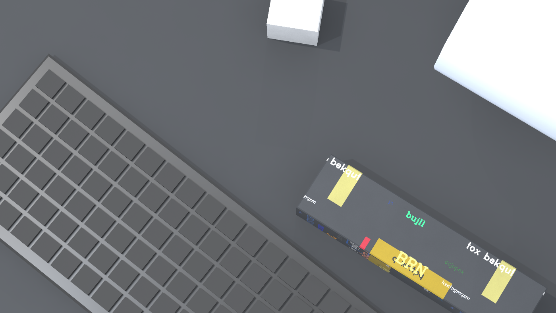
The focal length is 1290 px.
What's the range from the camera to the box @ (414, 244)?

The camera is 91 cm from the box @ (414, 244).

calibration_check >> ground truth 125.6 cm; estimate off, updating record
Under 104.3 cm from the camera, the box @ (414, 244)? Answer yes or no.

No

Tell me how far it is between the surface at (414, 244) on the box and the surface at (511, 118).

Straight line: 18.1 cm.

